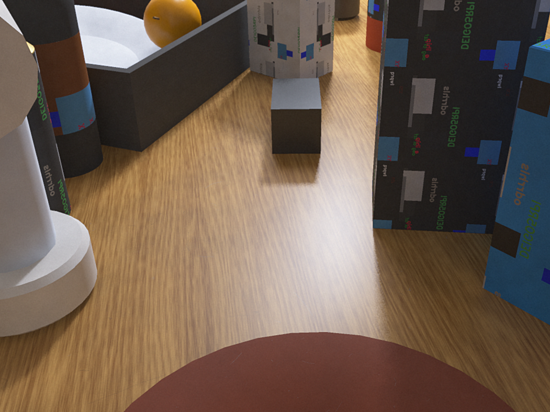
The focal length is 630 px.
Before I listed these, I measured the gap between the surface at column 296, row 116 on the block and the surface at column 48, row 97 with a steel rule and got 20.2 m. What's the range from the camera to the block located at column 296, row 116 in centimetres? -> Roughly 54.6 centimetres
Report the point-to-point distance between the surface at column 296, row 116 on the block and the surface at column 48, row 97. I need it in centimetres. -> Roughly 20.2 centimetres. The 20.2 m figure must have the wrong number or unit.
